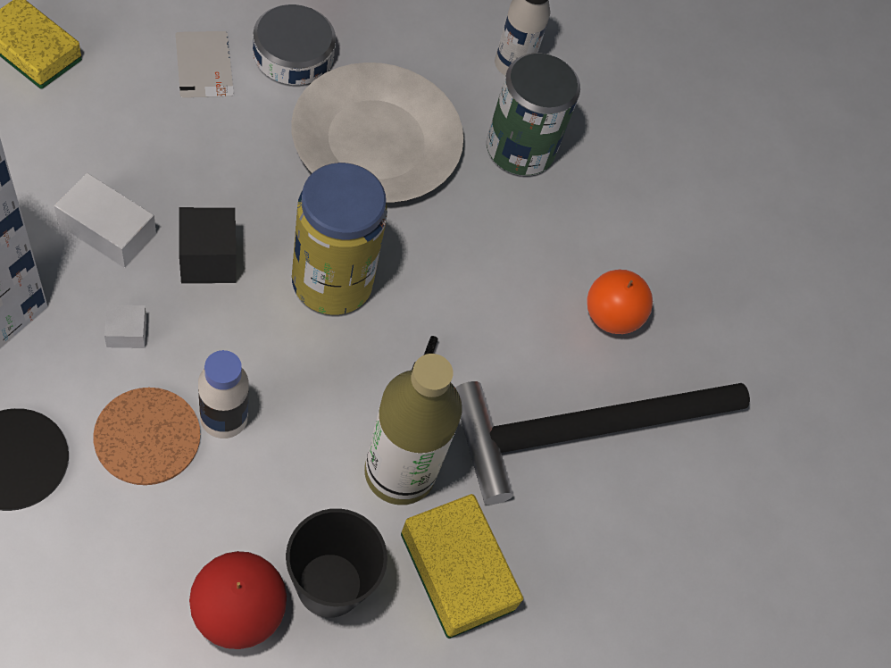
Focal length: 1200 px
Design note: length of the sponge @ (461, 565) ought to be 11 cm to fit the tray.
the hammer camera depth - 109 cm.
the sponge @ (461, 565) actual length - 10 cm.
